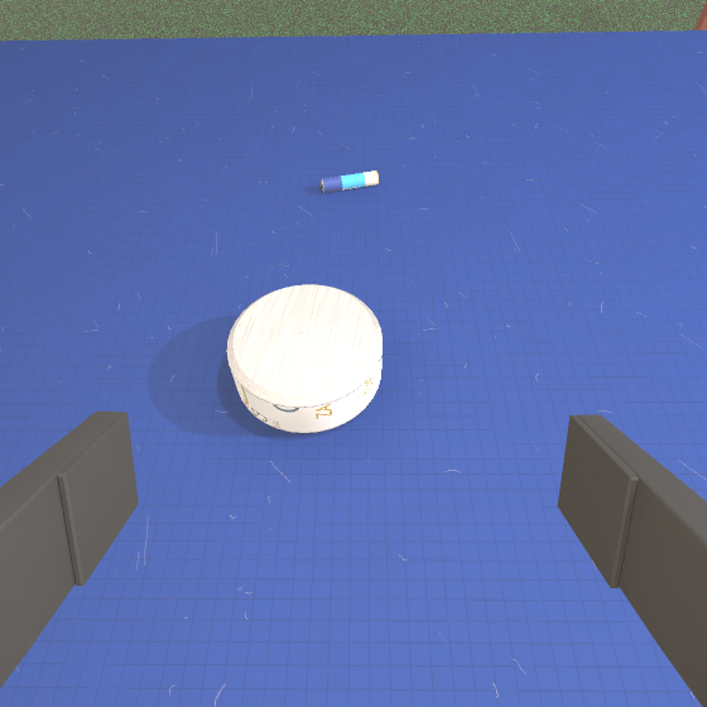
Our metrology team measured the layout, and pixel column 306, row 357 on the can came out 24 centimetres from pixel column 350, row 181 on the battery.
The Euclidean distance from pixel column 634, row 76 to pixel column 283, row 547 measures 67.9 centimetres.
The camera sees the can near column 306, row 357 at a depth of 35.3 centimetres.
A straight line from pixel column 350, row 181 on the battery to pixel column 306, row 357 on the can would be 24 centimetres long.
